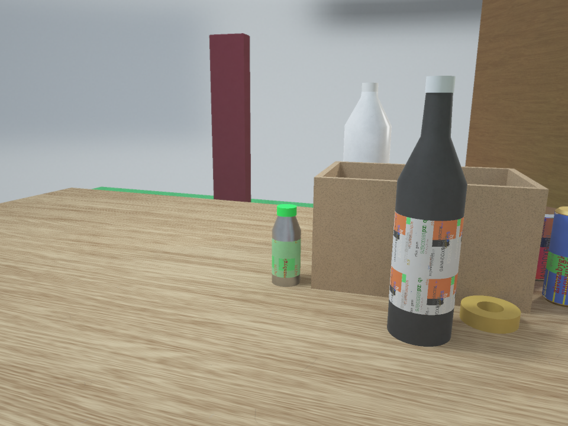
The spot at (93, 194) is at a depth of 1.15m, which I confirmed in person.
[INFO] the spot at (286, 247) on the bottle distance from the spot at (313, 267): 0.043m.
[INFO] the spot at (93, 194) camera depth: 1.15m.
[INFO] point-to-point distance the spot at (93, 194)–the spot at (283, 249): 0.764m.
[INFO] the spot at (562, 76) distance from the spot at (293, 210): 3.947m.
